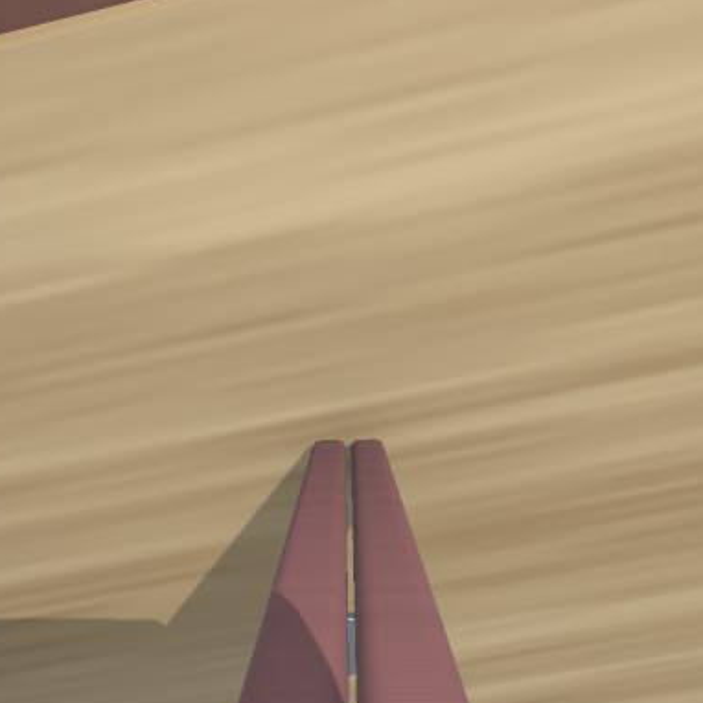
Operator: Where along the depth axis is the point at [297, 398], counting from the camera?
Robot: ~0.114 m
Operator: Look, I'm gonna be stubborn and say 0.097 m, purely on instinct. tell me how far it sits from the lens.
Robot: ~0.114 m
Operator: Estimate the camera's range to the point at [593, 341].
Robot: ~0.111 m
